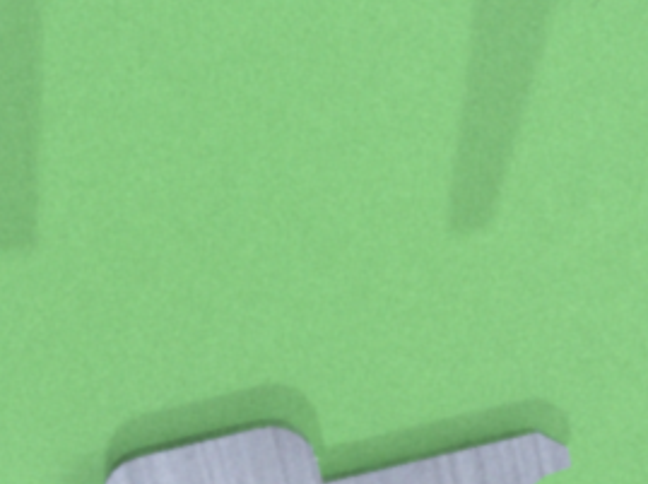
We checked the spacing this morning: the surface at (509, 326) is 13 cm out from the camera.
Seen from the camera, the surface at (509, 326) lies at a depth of 13 cm.
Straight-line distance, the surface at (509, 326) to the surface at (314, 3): 3.3 cm.
